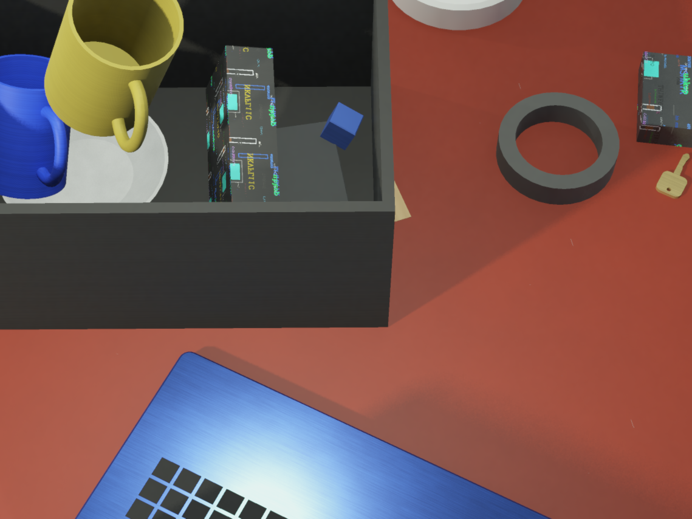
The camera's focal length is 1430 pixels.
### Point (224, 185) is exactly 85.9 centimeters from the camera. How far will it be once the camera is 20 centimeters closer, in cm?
65.9 centimeters

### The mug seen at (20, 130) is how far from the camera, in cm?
86 centimeters

